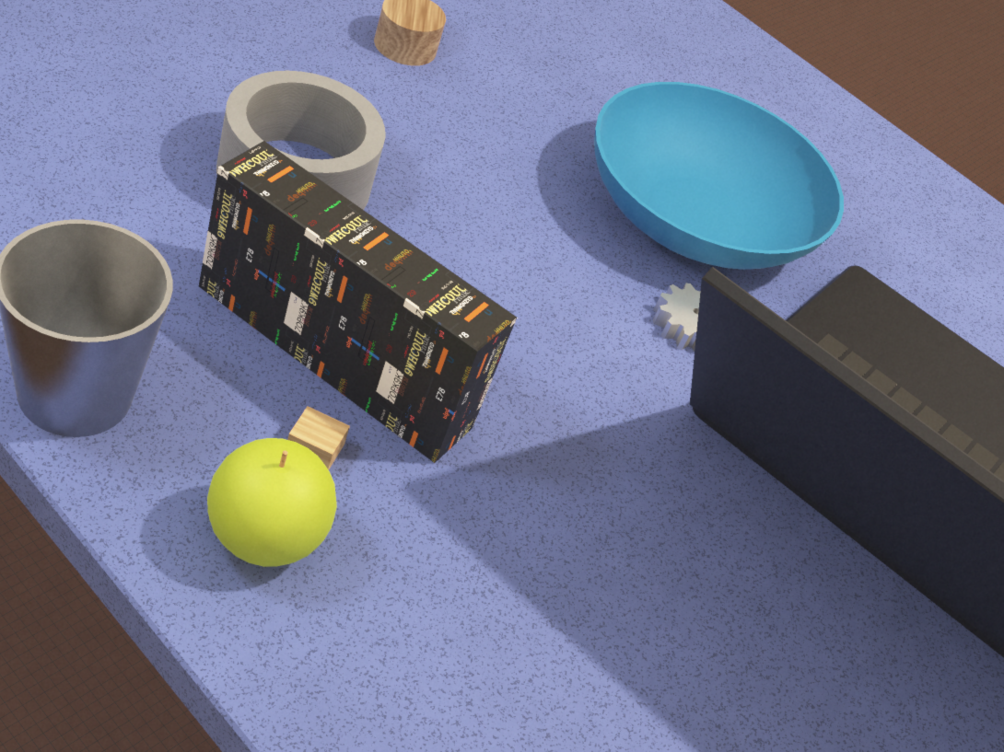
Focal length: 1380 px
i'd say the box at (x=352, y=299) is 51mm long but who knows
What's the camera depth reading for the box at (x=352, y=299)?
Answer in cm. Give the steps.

Real size ≈ 18.3 cm
Edge pixels: (212, 206), (485, 396)
Apparent size = √((485 − 212)² + (396 − 206)²) = 333 px
Depth = focal length × real size / apparent size = 1380 × 18.3 / 333 = 75.8 cm
